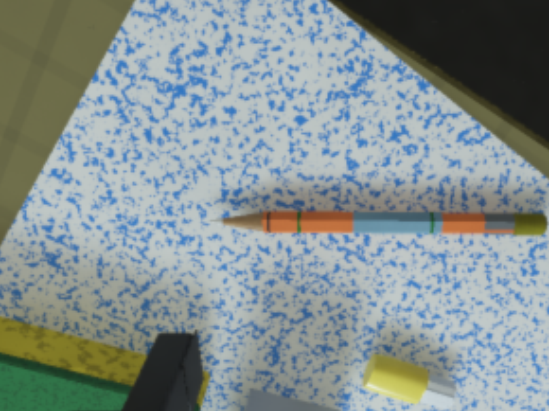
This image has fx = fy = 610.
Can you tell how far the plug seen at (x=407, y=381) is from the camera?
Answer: 25.9 cm
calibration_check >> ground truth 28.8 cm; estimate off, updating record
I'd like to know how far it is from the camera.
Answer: 28.8 cm
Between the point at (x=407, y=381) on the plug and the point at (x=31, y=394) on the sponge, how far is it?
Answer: 17.4 cm
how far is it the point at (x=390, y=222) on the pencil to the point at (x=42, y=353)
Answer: 17 cm
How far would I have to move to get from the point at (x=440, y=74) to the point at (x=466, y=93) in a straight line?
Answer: 1.4 cm
